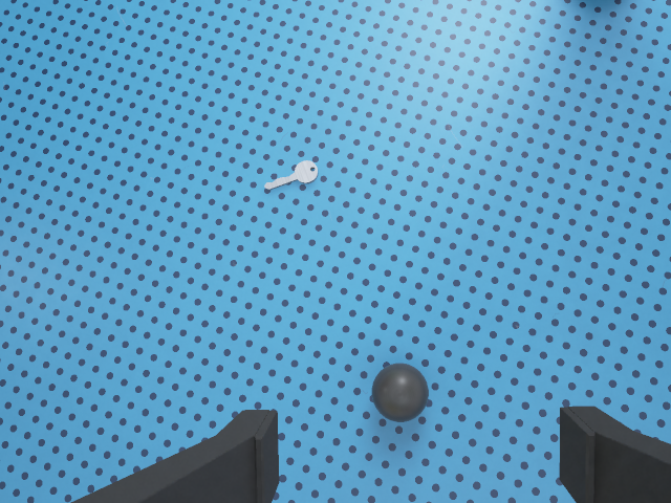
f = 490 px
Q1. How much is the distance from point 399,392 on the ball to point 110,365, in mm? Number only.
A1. 245

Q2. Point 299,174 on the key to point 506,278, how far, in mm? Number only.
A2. 196

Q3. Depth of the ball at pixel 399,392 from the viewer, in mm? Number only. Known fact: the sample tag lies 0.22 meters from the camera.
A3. 346

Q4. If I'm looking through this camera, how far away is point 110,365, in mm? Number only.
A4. 425

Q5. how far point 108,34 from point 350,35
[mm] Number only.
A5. 233

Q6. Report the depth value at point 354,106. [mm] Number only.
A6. 438

